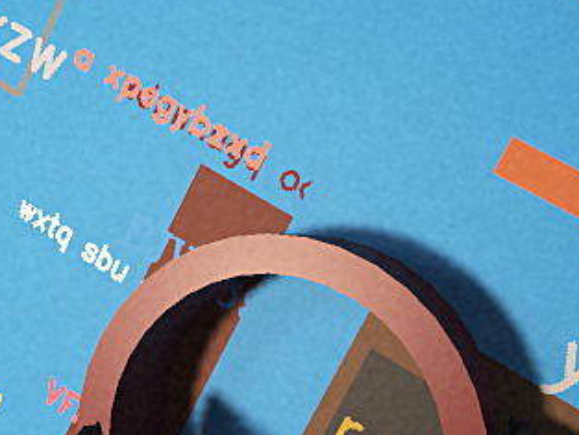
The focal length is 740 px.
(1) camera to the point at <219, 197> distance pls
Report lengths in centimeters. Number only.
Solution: 18.9
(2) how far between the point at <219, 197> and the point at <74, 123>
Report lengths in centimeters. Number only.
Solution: 4.6
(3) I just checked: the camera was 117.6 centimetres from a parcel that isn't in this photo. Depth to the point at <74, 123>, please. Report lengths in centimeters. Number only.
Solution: 20.4
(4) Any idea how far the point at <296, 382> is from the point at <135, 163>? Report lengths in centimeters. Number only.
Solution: 7
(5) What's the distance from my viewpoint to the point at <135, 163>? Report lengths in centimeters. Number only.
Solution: 19.7
